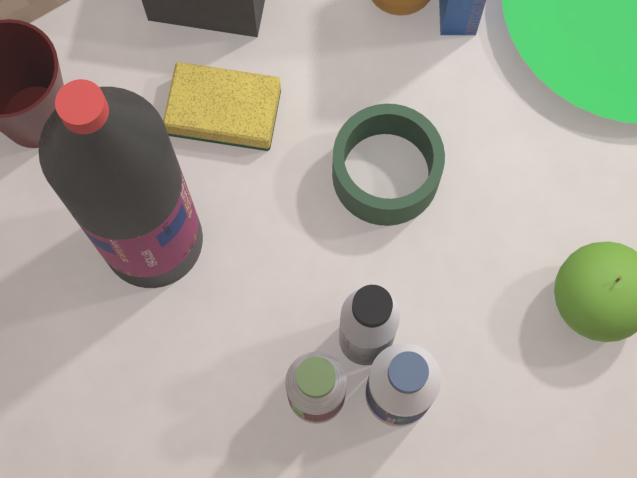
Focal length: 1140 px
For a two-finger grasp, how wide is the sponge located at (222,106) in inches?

2.6

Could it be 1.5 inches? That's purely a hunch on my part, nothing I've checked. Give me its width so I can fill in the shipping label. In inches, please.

2.6

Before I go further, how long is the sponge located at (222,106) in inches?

3.8

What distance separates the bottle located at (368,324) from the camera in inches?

32.9

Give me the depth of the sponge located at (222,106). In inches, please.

39.3

